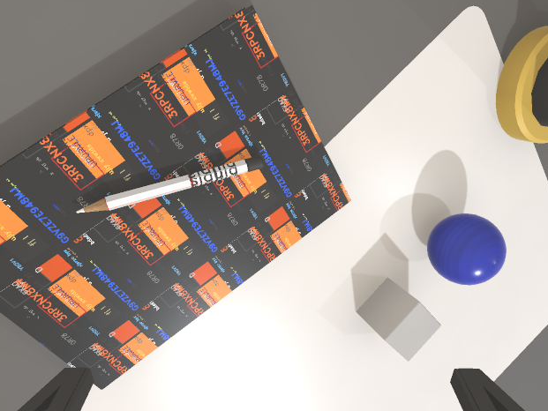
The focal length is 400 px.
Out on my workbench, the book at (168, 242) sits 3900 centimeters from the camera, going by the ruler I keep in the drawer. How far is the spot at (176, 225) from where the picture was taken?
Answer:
~23.3 centimeters
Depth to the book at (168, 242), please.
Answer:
That 3900 centimeters doesn't fit this picture. I'd estimate 23.5 centimeters.
